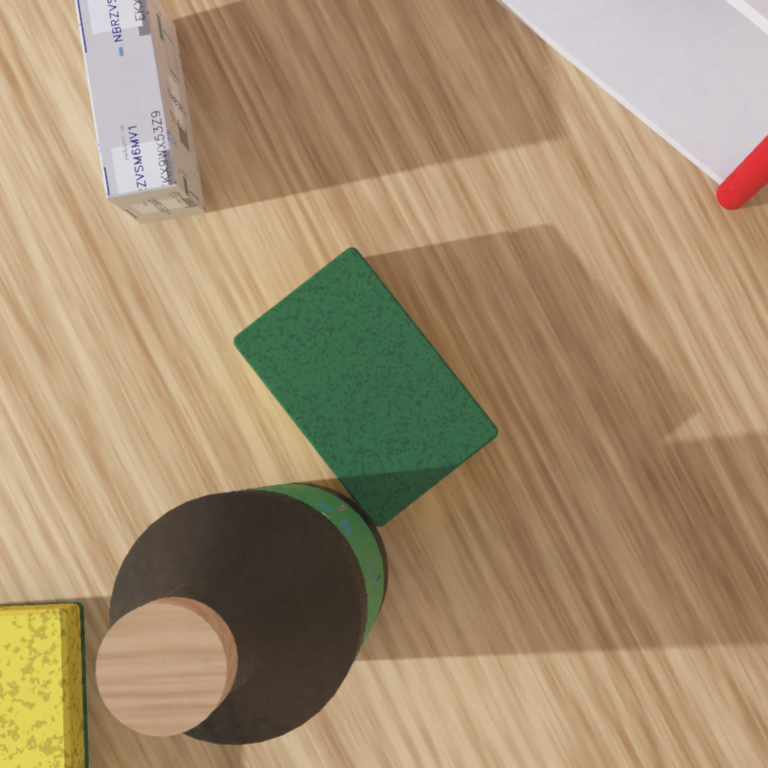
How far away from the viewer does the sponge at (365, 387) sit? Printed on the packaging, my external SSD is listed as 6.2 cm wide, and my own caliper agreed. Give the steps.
True size ~ 6.2 cm
Edge pixels: (304, 434), (427, 338)
Size in pixels = sqrt((427 - 304)**2 + (434 - 338)**2) = 156 px
Focal length ~ 1550 px
Depth = focal length * true size / size in pixels = 1550 * 6.2 / 156 = 61.6 cm
